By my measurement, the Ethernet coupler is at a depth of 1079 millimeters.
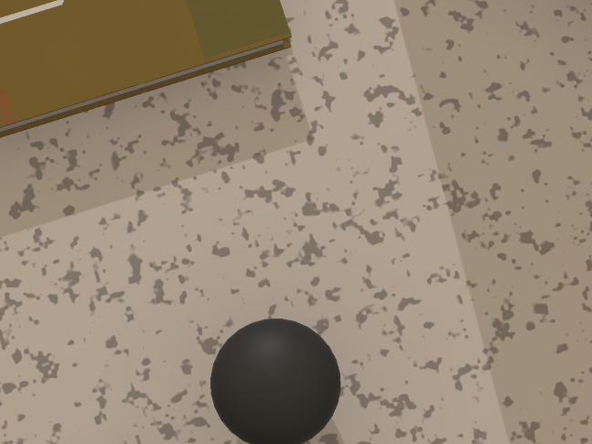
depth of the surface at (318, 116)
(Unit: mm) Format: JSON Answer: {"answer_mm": 520}
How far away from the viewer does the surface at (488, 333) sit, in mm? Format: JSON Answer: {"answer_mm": 511}
